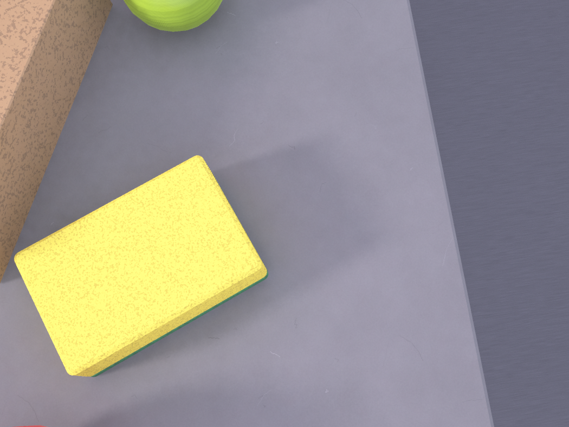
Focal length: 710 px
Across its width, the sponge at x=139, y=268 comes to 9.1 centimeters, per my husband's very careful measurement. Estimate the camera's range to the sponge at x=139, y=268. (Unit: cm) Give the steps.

Actual size = 9.1 cm (as stated)
Endpoints: (104, 205), (173, 332)
Apparent size = sqrt((173 - 104)^2 + (332 - 205)^2) = 145 px
Distance from the camera = focal length * actual size / apparent size = 710 * 9.1 / 145 = 44.6 cm
